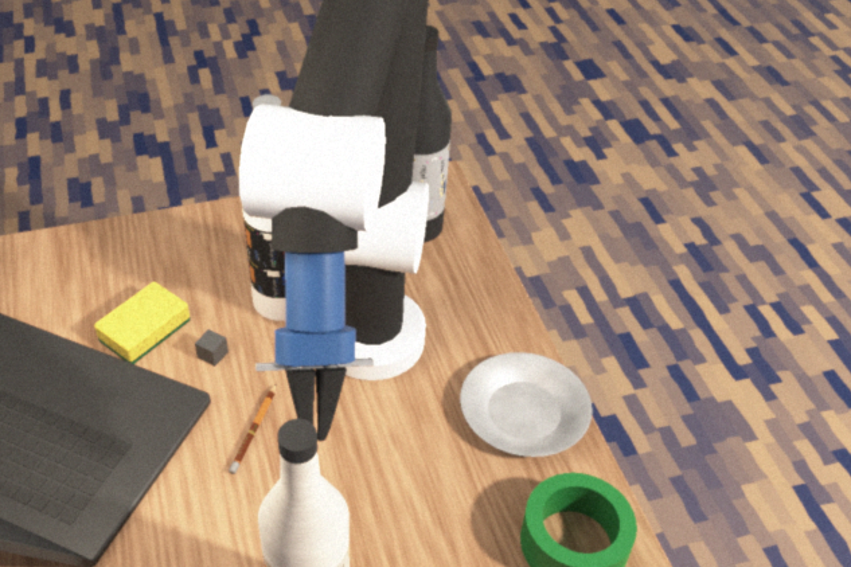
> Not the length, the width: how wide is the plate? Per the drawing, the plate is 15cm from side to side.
15cm
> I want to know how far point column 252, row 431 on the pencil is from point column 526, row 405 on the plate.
32.3cm
